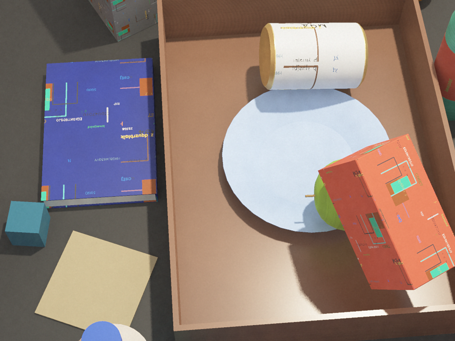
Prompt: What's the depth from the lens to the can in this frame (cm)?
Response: Around 90.7 cm

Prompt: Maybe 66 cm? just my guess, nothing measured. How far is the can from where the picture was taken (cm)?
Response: Around 90.7 cm

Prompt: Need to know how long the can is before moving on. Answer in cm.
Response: Around 12.4 cm

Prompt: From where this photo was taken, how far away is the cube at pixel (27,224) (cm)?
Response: Around 86.6 cm

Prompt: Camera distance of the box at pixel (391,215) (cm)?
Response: Around 74.1 cm

